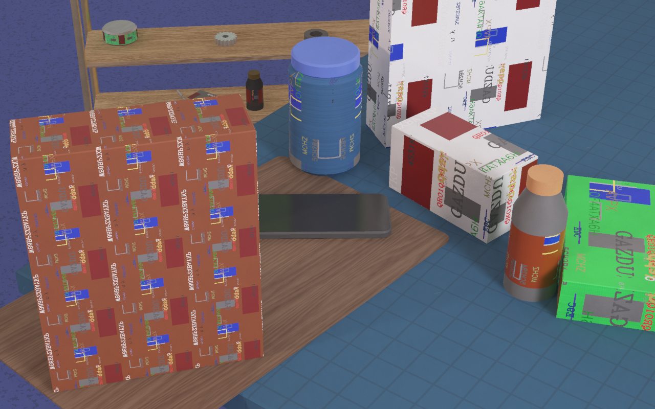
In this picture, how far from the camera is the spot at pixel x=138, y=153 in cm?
74.2 centimeters
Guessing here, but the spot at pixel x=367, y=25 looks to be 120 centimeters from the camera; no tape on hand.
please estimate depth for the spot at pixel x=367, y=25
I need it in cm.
272 centimeters
